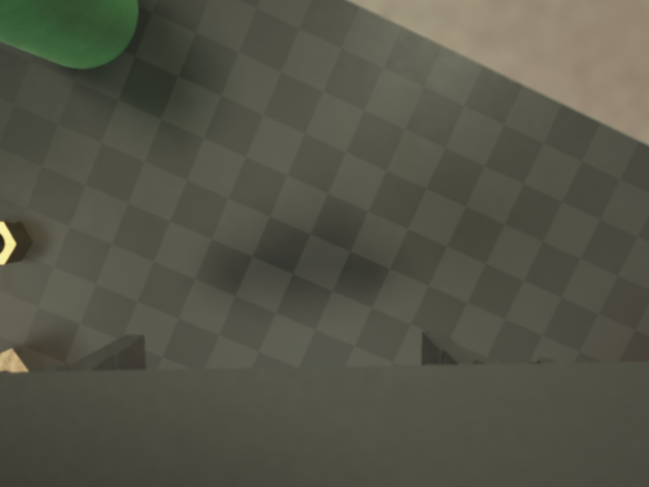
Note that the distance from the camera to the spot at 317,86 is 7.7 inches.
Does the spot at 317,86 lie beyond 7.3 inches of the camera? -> Yes.
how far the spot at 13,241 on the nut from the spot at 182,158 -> 3.9 inches.
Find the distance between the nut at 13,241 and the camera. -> 7.4 inches.
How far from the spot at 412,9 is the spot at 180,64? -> 31.3 inches.
